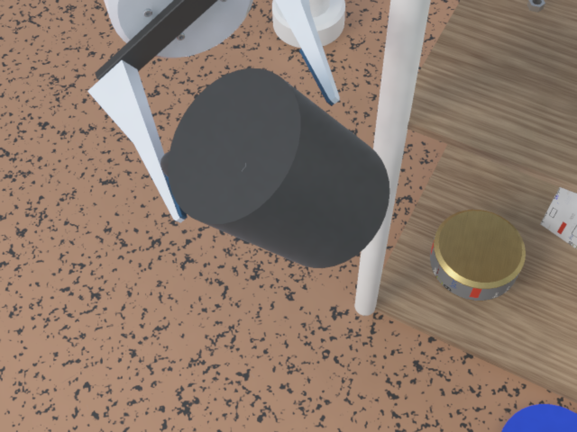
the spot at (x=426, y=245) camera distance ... 28.2 in
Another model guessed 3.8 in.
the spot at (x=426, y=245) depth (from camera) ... 28.2 in
